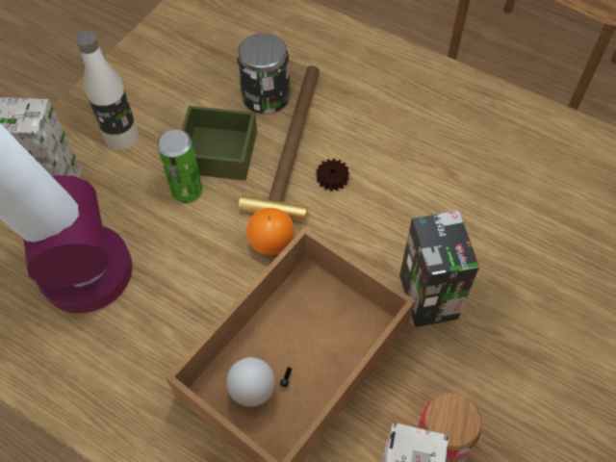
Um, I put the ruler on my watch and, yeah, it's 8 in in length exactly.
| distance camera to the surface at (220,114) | 48 in |
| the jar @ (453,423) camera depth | 34 in |
